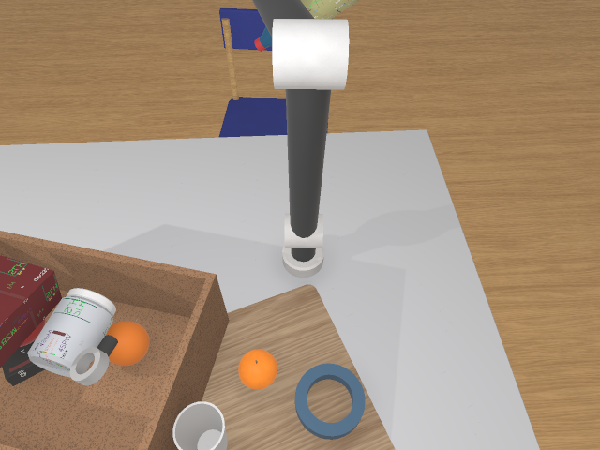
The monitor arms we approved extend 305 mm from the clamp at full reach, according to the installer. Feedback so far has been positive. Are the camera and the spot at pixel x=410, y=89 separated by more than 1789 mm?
Yes
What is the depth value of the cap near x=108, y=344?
687 mm
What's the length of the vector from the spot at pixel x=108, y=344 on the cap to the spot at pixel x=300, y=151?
435 mm
